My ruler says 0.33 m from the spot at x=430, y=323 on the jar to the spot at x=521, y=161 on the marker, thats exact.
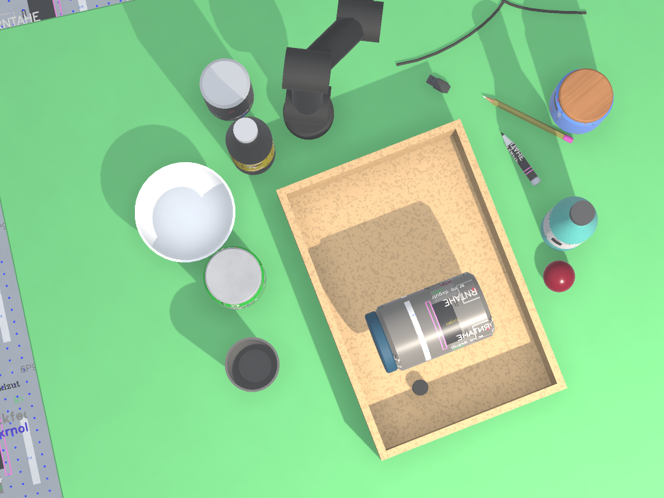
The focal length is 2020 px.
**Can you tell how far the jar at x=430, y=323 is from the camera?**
3 m

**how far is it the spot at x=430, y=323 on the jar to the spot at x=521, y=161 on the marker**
0.33 m

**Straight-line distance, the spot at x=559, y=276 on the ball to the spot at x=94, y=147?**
0.76 m

